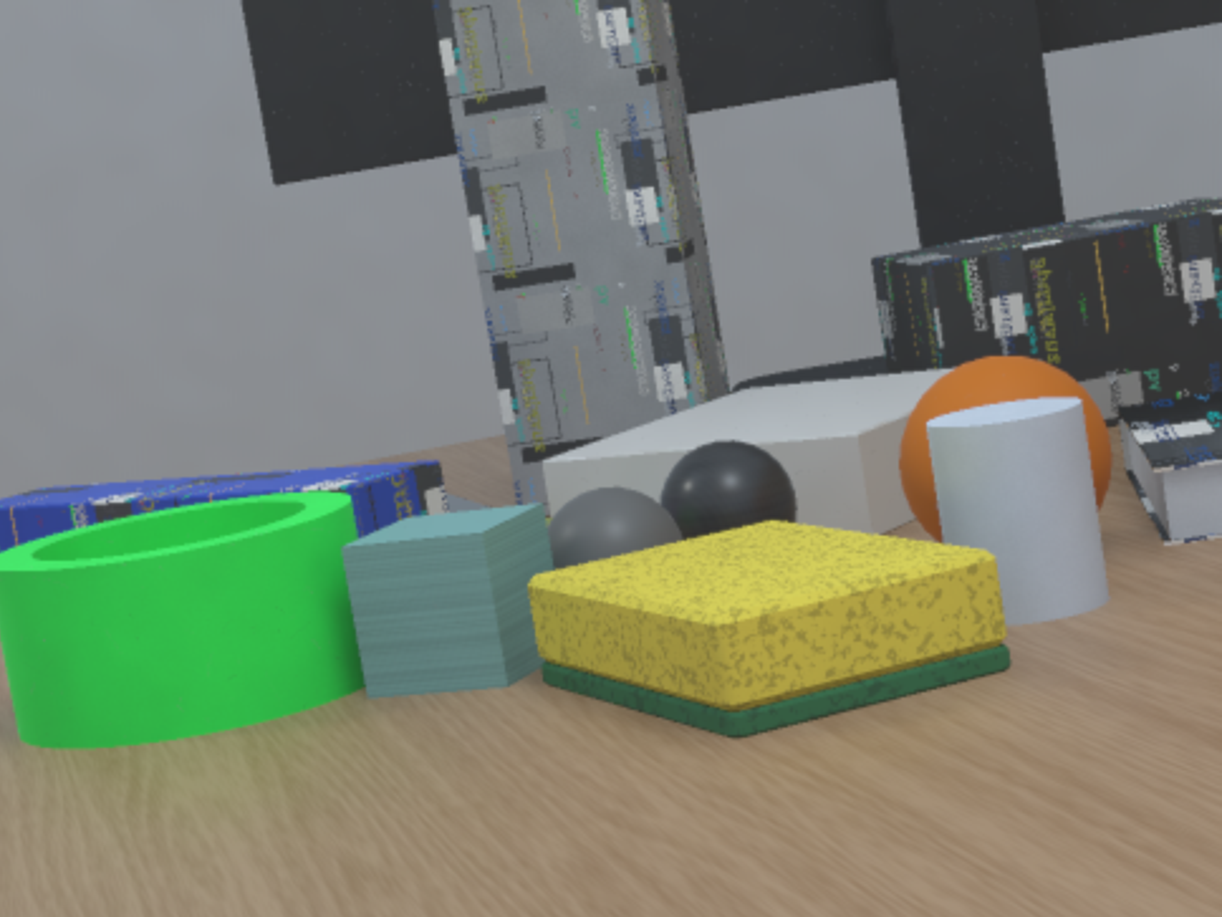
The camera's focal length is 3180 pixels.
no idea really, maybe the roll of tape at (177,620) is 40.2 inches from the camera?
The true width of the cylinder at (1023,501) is 1.4 inches.
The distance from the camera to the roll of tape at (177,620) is 32.2 inches.
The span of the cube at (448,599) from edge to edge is 1.8 inches.
